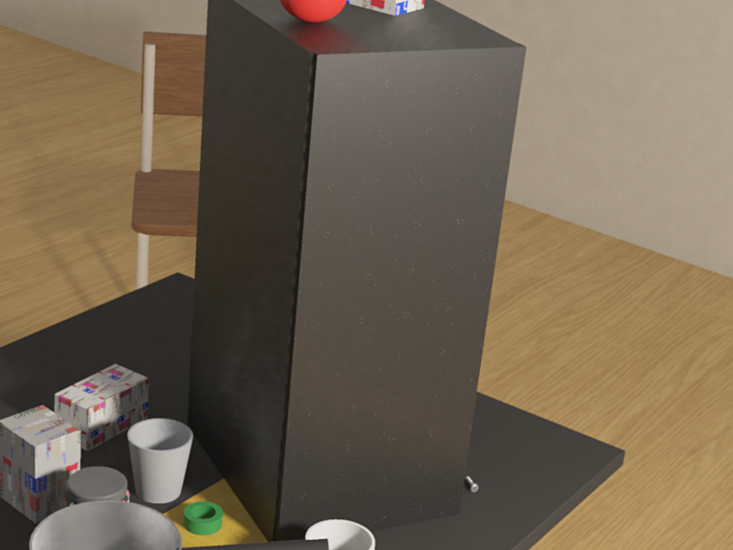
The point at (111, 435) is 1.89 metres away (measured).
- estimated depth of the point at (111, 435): 1.89 metres
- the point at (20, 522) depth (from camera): 1.7 metres
